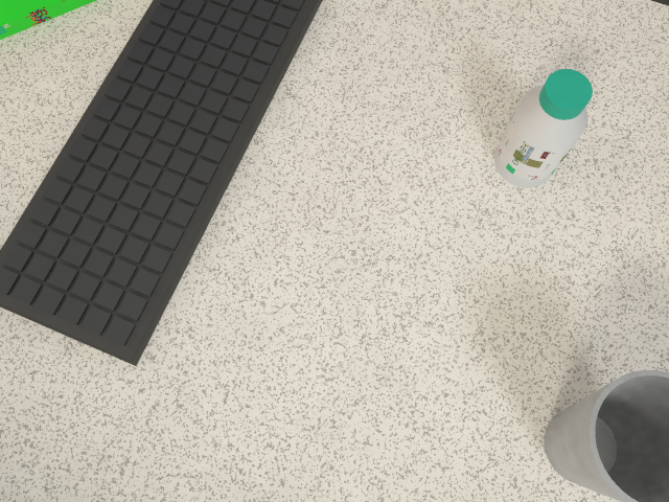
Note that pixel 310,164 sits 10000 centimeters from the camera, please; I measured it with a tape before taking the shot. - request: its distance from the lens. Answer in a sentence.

10000 centimeters can't be right. It looks like about 50 centimeters.

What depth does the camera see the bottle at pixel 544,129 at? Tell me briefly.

Looks like 42 centimeters.

